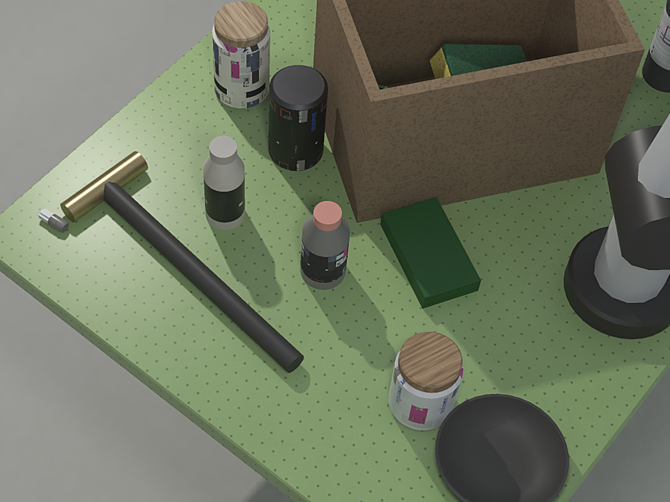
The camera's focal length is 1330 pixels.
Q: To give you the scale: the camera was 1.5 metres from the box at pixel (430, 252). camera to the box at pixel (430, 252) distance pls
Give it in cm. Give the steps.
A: Depth = 150.0 cm (your figure)
There's nothing to calculate: the depth is 150.0 cm.
